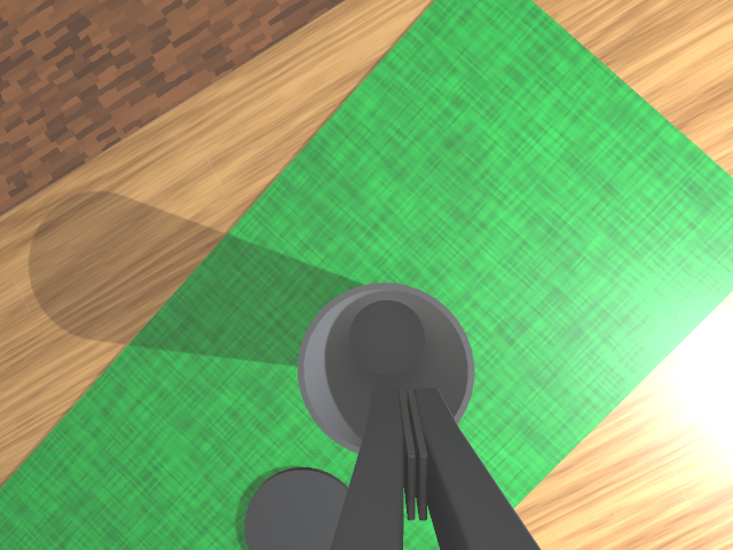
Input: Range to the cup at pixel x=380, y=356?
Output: 0.264 m
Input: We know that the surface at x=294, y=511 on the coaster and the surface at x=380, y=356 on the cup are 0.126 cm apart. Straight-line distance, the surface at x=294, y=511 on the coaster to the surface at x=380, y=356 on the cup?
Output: It looks closer to 0.126 m, so I'd double-check that 0.126 cm.
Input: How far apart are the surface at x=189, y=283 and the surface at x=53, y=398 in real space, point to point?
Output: 0.136 m
